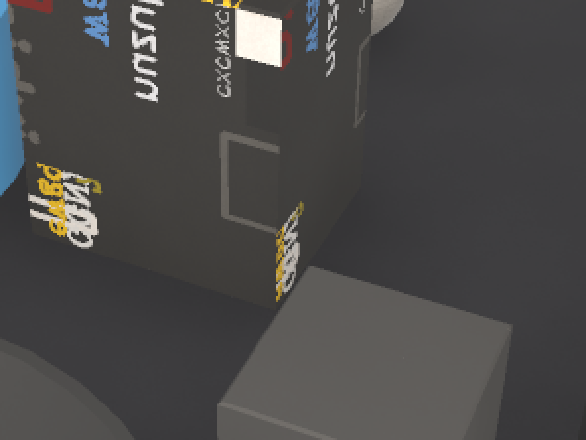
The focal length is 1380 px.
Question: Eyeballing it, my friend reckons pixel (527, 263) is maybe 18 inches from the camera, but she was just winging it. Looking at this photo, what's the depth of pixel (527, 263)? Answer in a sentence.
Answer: That's 14 inches.

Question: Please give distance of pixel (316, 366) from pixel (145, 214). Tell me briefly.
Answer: 3 inches

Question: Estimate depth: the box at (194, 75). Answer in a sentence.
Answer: I'd say 12 inches.

